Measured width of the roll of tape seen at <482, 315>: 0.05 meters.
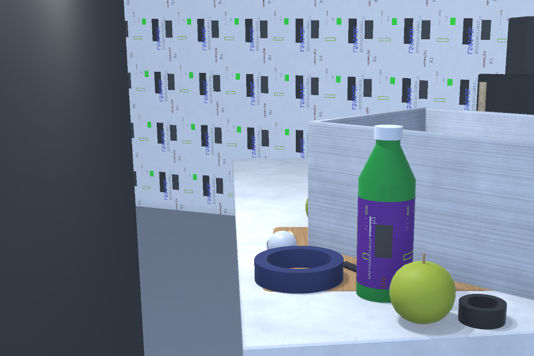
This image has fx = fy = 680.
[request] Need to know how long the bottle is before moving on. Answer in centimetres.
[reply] Approx. 20.2 centimetres
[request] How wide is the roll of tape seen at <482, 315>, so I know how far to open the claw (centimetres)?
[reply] 5 centimetres
